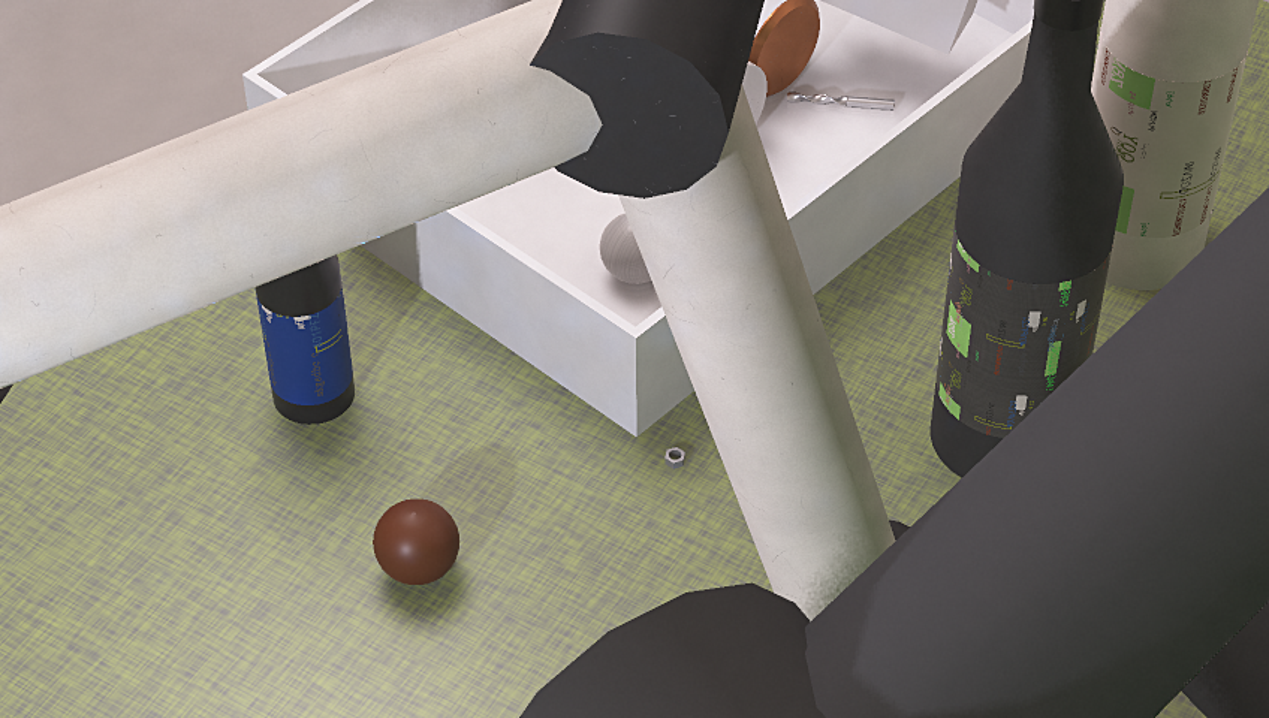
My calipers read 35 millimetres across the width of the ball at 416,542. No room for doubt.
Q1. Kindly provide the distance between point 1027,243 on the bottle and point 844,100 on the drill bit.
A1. 290 millimetres

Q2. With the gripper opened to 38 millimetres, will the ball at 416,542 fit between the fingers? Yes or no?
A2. yes

